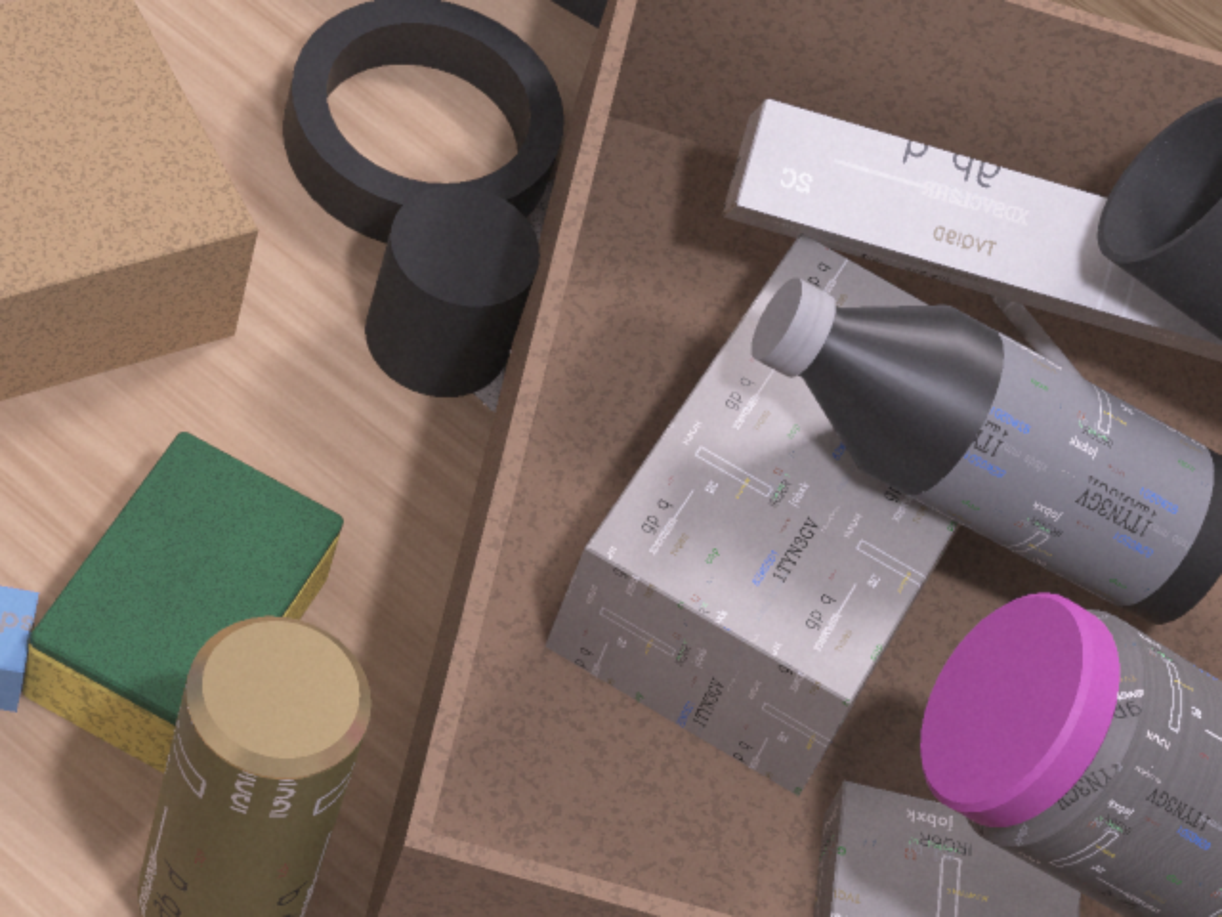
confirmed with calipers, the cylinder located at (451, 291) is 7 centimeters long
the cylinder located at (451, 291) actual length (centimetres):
7
